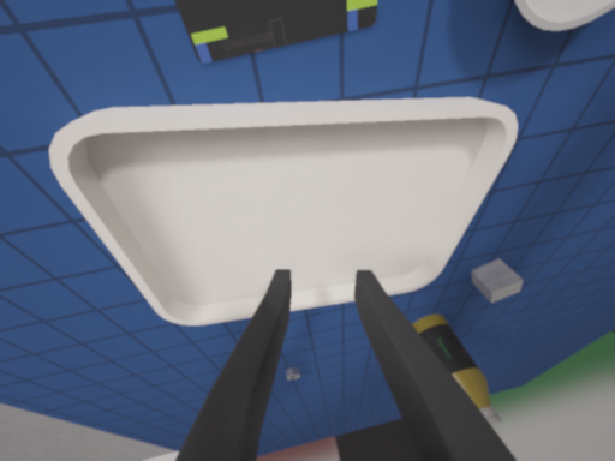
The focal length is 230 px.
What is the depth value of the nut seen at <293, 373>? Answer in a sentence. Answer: I'd estimate 0.349 m.
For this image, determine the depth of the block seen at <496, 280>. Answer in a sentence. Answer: I'd say 0.253 m.
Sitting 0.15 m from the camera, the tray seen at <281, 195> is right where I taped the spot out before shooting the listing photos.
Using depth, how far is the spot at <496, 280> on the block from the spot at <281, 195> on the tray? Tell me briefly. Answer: Straight line: 0.244 m.
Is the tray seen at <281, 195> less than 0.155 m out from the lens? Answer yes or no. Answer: yes
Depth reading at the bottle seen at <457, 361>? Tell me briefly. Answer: 0.268 m from the camera.
